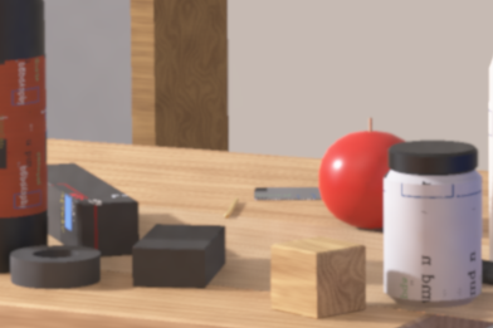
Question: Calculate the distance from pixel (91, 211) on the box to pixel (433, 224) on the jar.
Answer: about 30 centimeters

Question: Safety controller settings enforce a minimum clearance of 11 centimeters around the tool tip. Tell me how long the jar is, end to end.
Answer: about 11 centimeters

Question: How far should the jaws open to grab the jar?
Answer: about 6 centimeters

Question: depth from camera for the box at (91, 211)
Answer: about 266 centimeters

